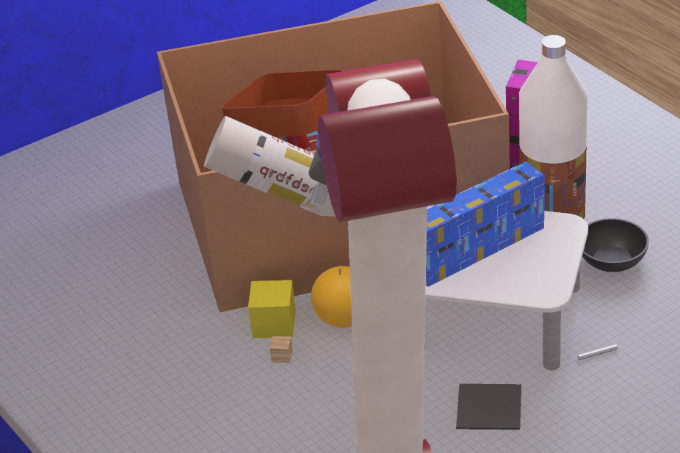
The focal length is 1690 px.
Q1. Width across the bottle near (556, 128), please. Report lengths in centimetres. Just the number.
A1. 9

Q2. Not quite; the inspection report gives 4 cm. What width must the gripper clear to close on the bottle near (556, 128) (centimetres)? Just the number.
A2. 4

